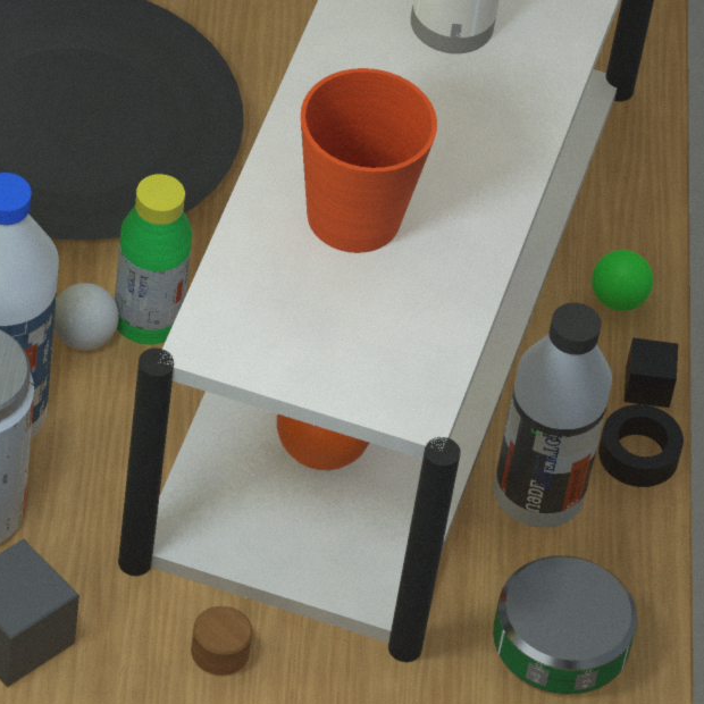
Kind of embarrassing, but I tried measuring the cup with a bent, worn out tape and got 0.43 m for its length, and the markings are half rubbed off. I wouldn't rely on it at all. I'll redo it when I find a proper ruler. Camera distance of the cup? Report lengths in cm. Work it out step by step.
Actual size ≈ 10.8 cm
Endpoints: (322, 240), (387, 71)
Size in the image = √((387 − 322)² + (240 − 71)²) = 181 px
Focal length ≈ 4600 px
Distance = focal length × actual size ÷ size in the image = 4600 × 10.8 ÷ 181 = 274.5 cm
